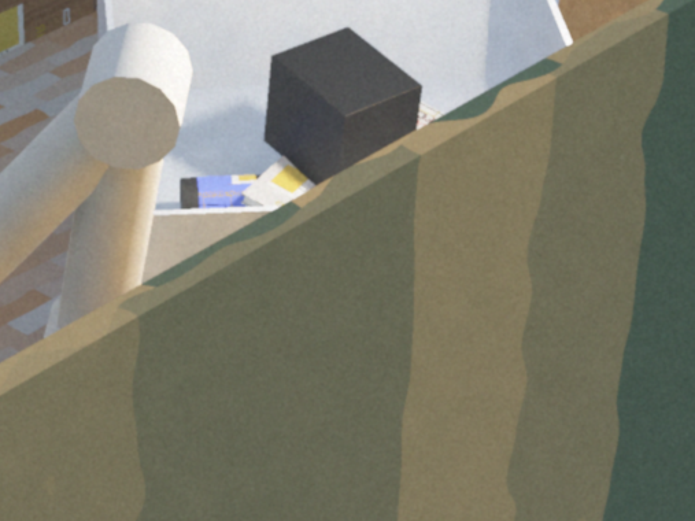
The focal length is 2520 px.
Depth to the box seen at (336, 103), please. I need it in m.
2.22
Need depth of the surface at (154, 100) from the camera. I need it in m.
1.76
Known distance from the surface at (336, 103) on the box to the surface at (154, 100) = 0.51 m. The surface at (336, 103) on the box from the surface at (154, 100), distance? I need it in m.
0.51
